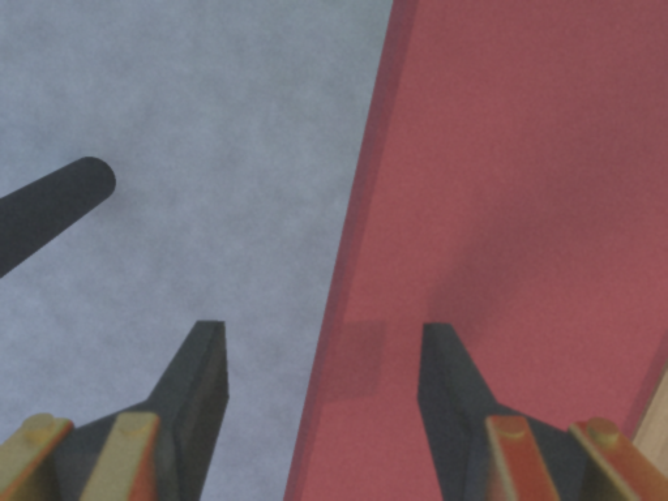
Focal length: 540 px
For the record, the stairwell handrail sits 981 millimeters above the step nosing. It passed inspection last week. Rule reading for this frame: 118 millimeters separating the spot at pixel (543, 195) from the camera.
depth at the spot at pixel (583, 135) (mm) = 113
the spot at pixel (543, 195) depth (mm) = 118
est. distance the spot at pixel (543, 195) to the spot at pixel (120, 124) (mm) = 1011
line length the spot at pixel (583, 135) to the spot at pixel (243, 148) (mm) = 951
